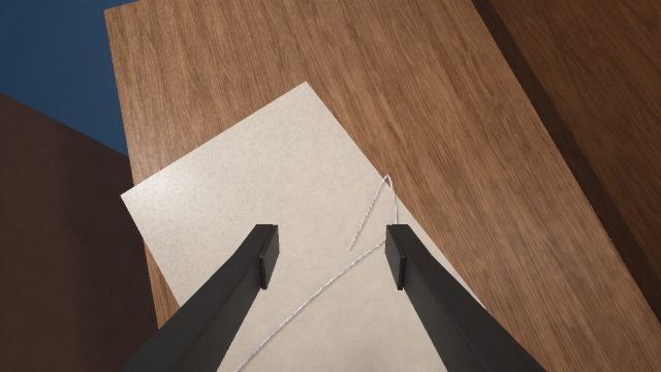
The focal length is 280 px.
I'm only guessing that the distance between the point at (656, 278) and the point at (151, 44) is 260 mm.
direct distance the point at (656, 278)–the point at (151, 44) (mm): 903
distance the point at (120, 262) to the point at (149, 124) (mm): 532
